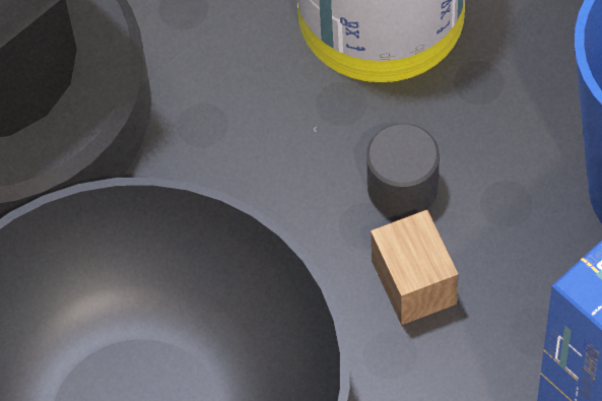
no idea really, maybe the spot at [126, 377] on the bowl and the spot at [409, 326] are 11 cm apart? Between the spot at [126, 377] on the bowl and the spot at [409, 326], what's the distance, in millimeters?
98 mm
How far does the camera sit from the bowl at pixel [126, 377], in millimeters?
804 mm
